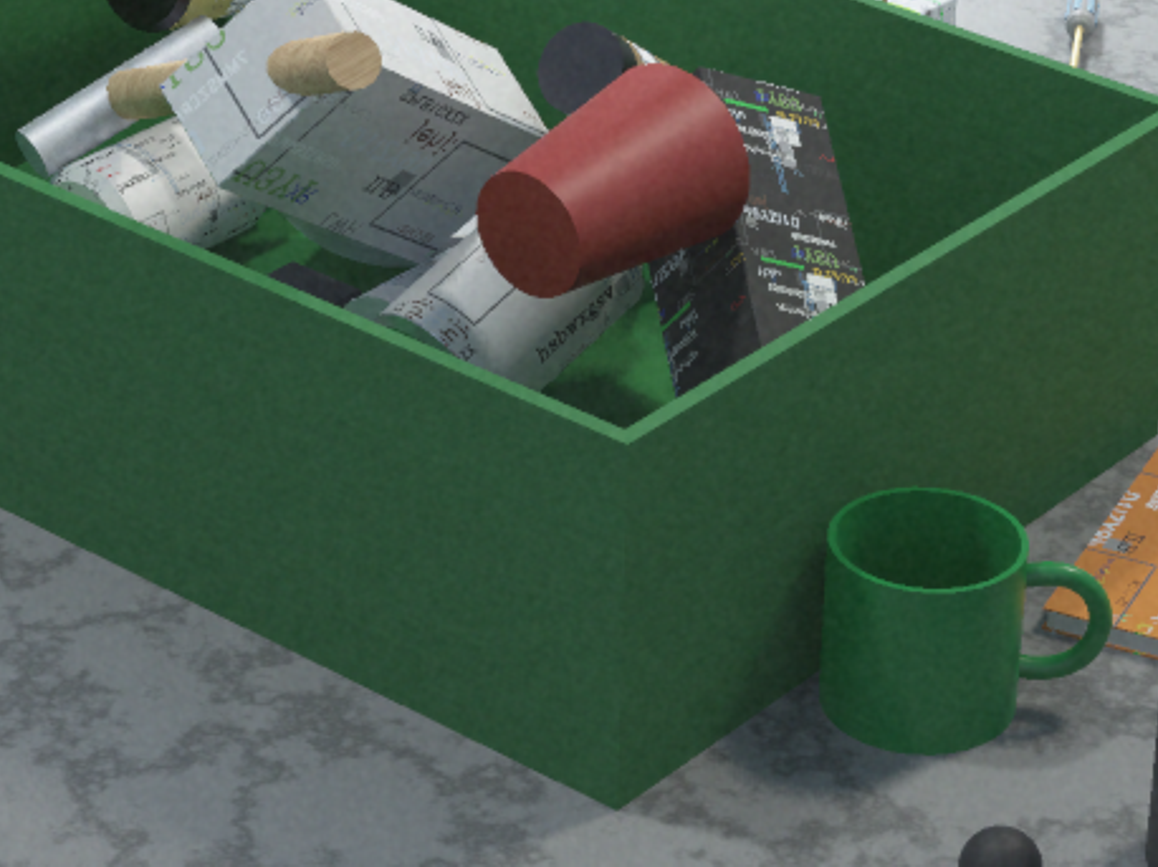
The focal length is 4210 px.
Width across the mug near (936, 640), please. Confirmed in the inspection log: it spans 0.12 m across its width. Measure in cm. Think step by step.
Real span = 12.0 cm, as given
So the width is 12.0 cm.
